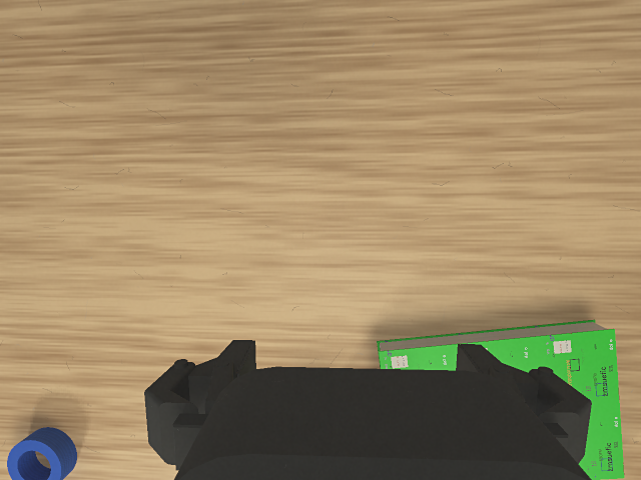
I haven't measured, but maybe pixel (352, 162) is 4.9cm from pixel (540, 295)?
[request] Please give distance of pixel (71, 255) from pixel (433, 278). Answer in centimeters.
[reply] 31.5cm
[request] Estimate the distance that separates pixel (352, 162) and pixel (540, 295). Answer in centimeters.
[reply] 18.6cm
